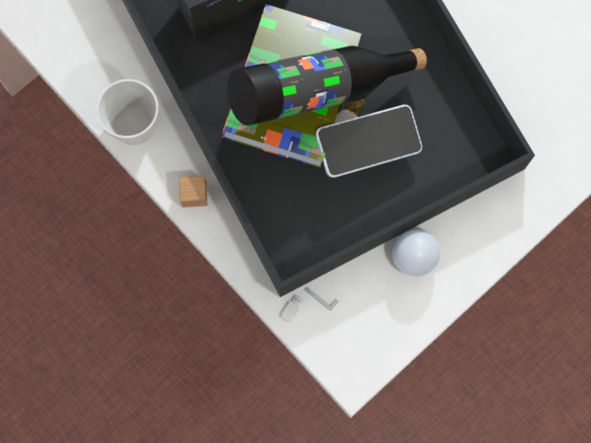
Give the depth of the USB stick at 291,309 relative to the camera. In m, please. 1.68 meters
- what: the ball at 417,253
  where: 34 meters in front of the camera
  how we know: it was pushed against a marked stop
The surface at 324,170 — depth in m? 1.73 meters
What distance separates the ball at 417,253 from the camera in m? About 1.64 meters, going by the photo. Is 34 meters a typo?
